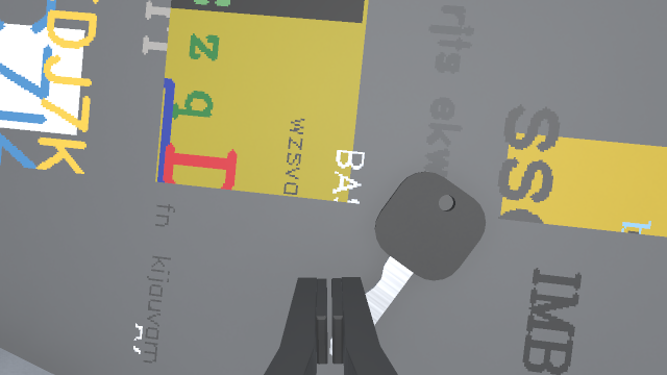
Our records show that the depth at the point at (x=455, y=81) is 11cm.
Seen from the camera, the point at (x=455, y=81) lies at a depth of 11cm.
